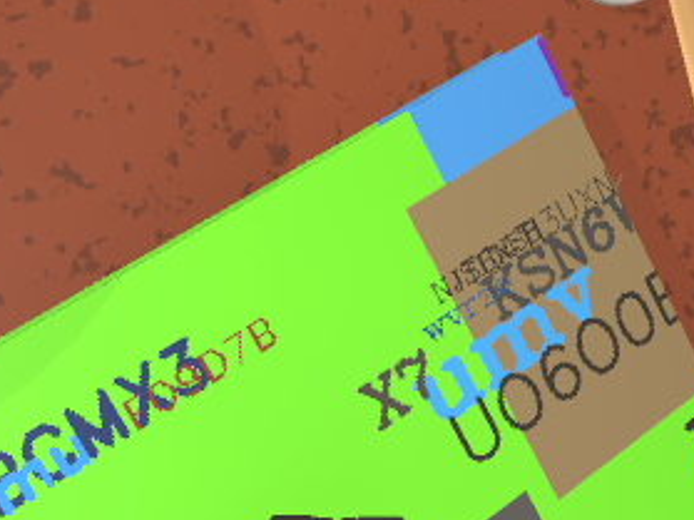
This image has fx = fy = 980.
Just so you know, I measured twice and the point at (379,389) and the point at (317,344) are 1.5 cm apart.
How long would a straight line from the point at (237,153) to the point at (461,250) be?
4.7 cm.

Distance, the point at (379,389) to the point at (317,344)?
1.5 cm.

